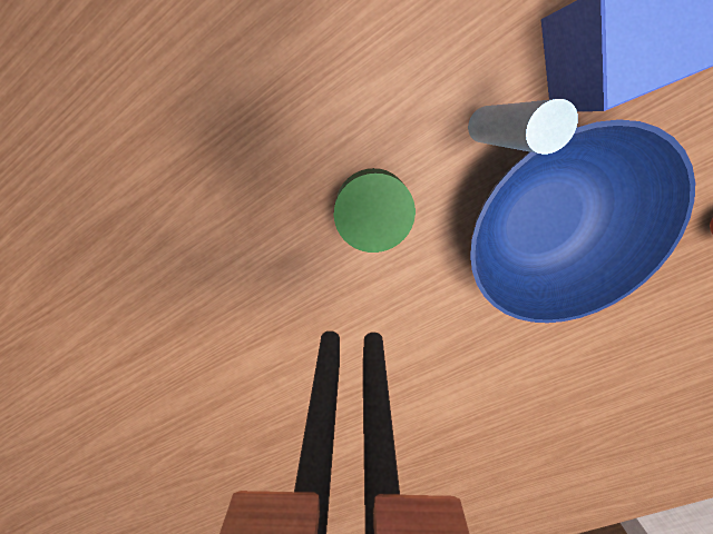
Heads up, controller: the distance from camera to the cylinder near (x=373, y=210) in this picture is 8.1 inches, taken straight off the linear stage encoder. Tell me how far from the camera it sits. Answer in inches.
That's given as 8.1 inches.
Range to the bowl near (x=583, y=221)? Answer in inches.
The depth is 9.1 inches.
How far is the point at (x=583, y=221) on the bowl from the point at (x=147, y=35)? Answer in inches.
I get 12.9 inches.
